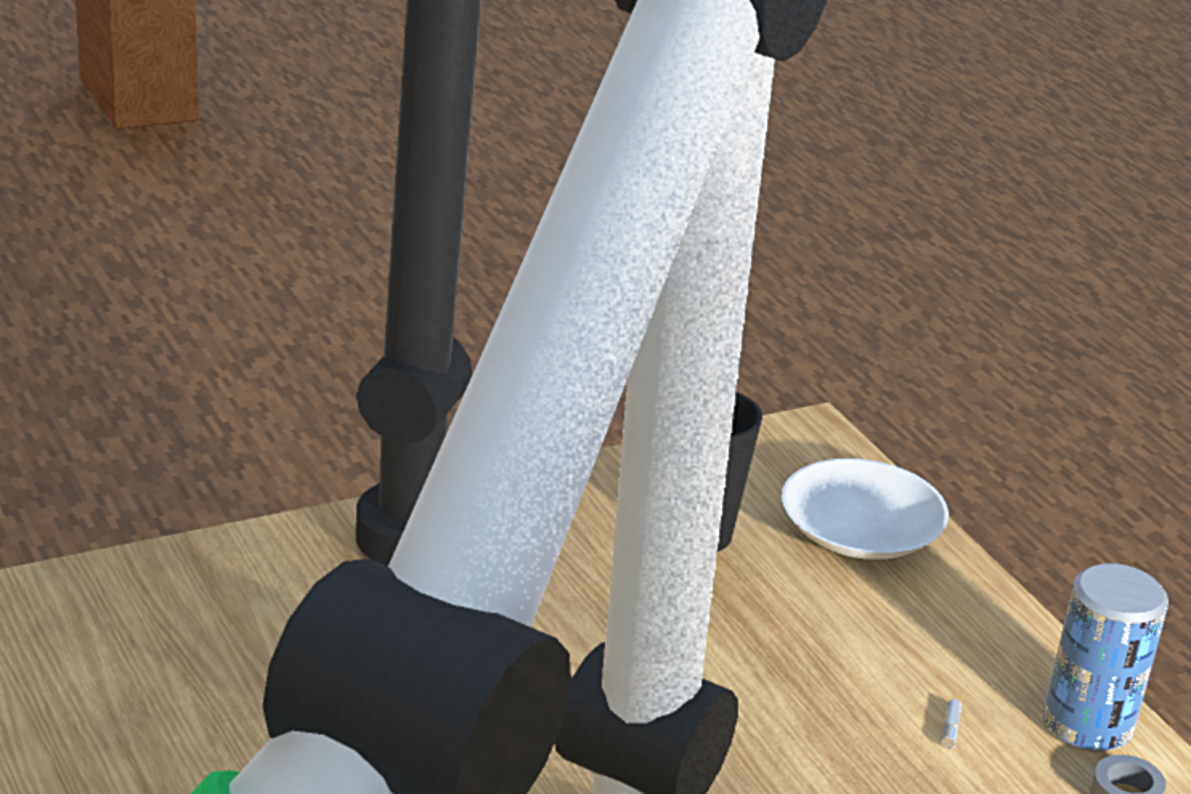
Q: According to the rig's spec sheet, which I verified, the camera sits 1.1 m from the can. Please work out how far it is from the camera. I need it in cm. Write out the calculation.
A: Depth: about 110.0 cm, as given
No estimate is needed, so the answer is 110.0 cm.
